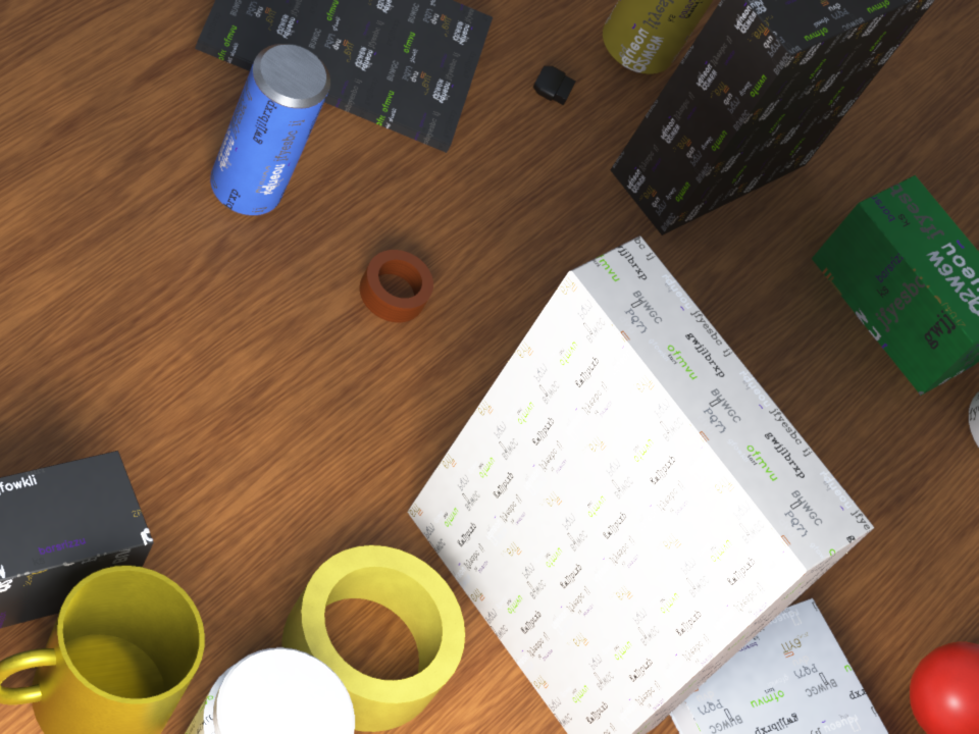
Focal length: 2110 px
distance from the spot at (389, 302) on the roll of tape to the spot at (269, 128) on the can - 5.9 inches
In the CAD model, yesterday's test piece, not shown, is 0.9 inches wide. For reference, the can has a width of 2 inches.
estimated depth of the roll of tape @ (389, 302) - 57 inches
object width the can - 2 inches
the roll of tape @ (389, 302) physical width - 1.9 inches
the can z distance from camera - 54.7 inches
